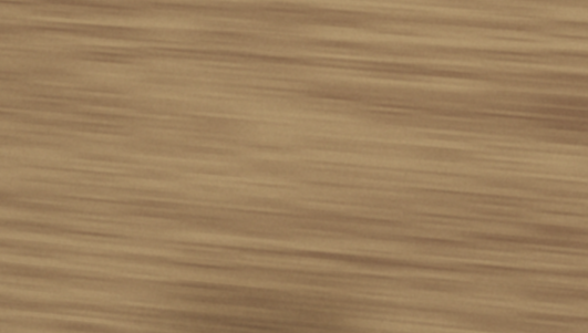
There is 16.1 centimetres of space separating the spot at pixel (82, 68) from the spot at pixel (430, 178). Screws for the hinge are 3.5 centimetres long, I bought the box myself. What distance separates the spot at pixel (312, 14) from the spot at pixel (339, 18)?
~1.2 centimetres
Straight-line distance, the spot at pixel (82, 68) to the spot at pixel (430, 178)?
16.1 centimetres
